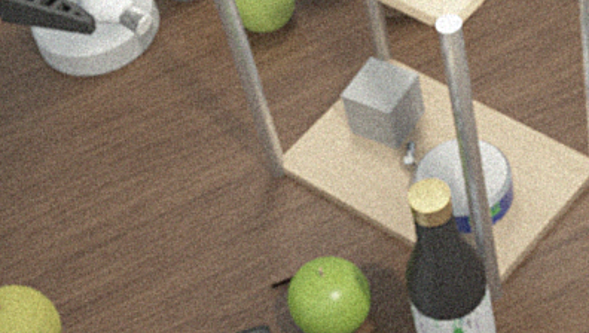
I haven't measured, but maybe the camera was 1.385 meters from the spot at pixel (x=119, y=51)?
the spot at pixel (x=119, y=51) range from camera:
1.569 meters
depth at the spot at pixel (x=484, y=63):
1.499 meters
